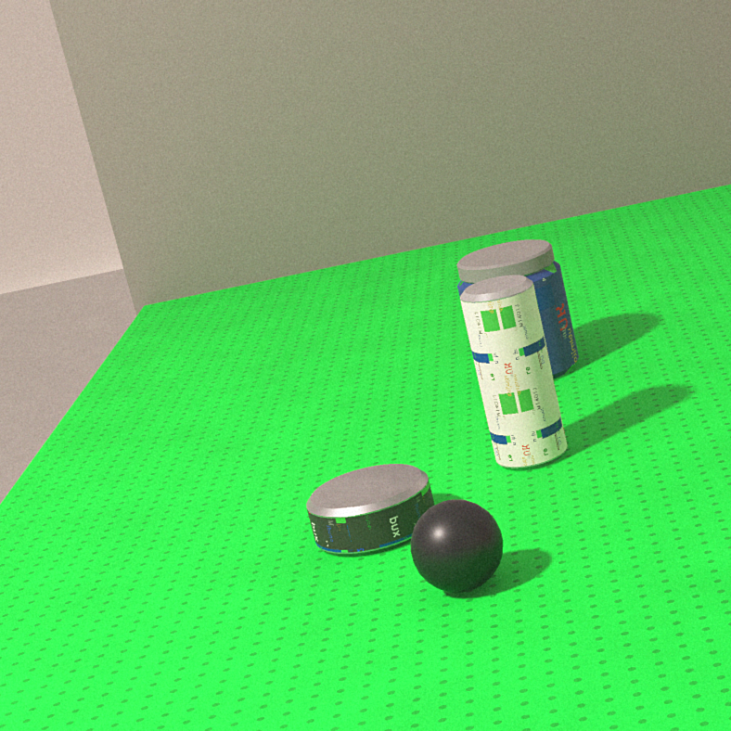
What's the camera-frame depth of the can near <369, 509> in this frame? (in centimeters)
114.8cm
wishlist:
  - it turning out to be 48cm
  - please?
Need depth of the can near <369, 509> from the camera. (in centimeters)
114.8cm
